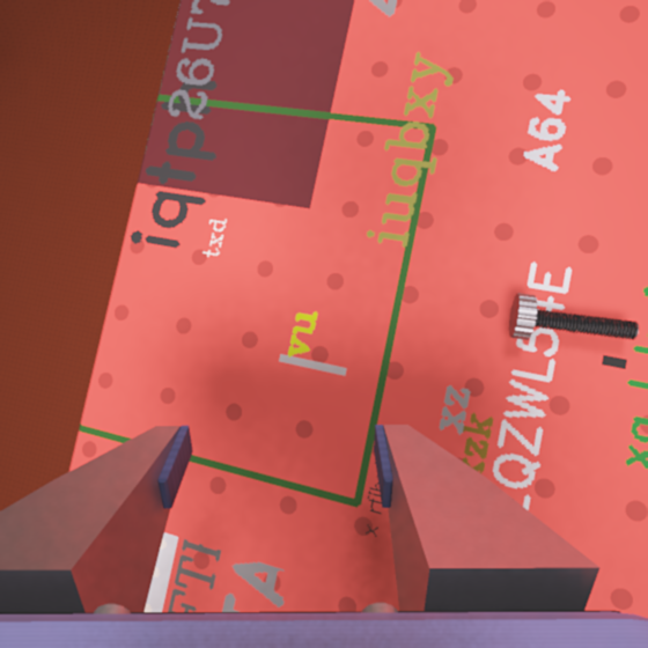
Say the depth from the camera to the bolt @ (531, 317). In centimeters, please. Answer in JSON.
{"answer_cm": 14.2}

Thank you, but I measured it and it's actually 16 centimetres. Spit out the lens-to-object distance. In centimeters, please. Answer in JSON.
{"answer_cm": 16}

